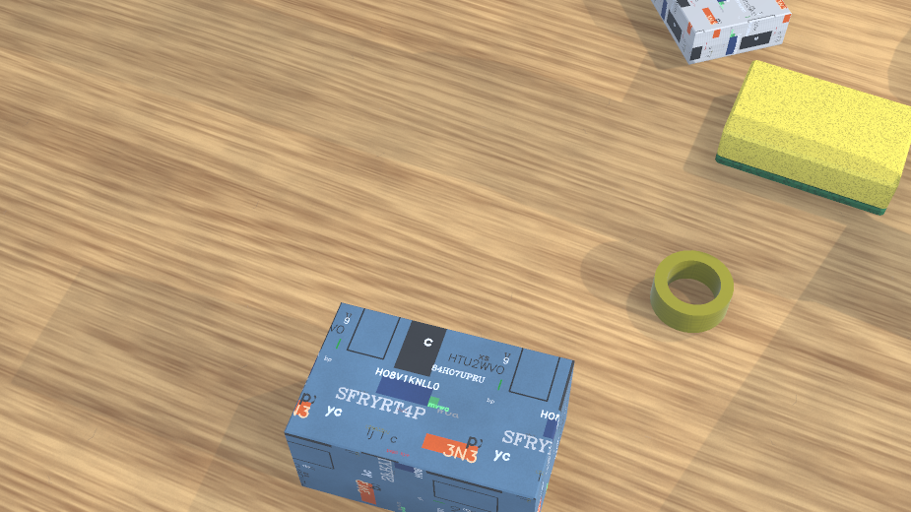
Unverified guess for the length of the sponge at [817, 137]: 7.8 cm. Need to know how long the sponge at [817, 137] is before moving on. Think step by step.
Depth ≈ 68.4 cm
Edge pixels: (733, 108), (904, 164)
Span in the image = √((904 - 733)² + (164 - 108)²) = 180 px
Focal length ≈ 1070 px
Real span = depth × span in the image / focal length = 68.4 × 180 / 1070 = 11.5 cm
